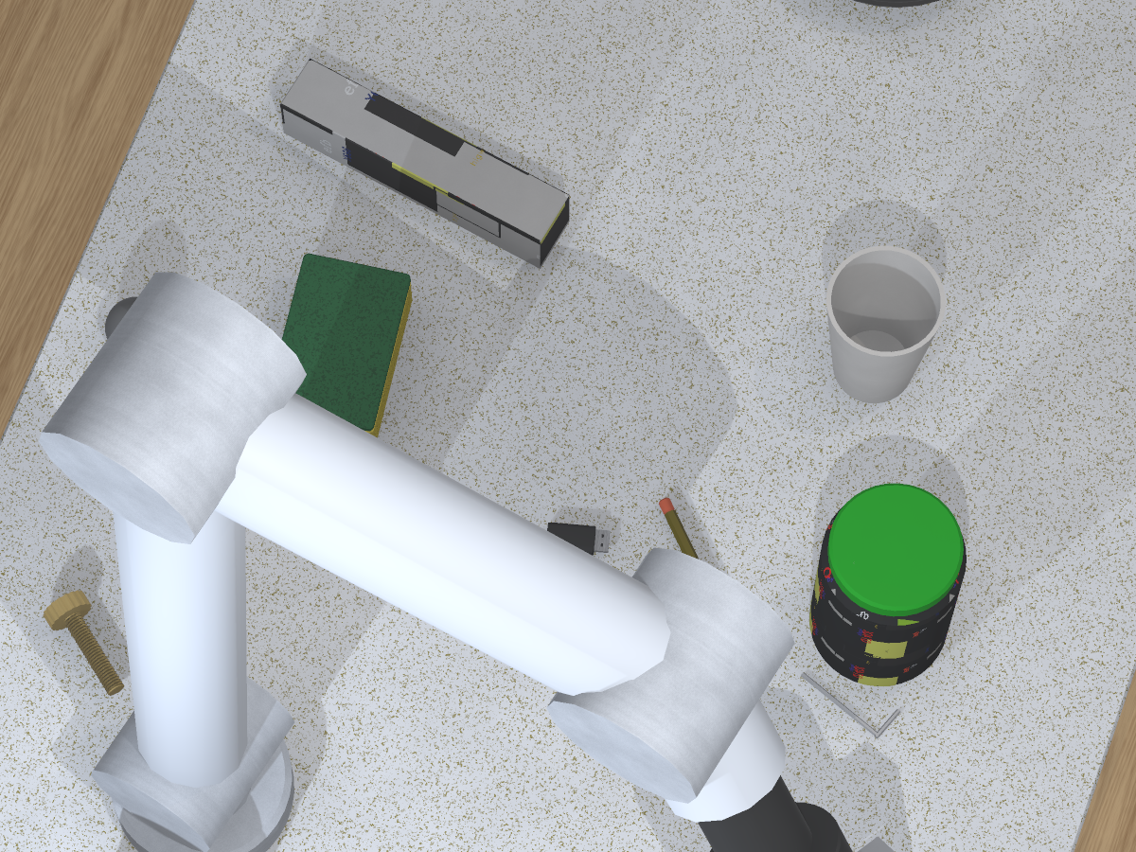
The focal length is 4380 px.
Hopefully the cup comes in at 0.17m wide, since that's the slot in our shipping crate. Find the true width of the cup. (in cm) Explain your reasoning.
Depth ≈ 270.1 cm
Endpoints: (828, 324), (940, 324)
Size in pixels = 940 − 828 = 112 px
True size = depth × size in pixels ÷ focal length = 270.1 × 112 ÷ 4380 = 6.9 cm
